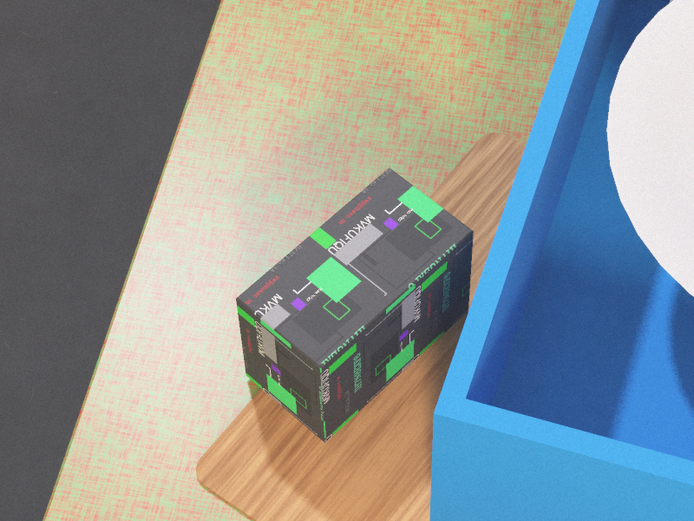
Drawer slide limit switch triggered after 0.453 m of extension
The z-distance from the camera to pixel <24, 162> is 1.943 m.
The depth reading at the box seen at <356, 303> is 0.946 m.
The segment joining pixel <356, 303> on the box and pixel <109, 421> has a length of 0.16 m.
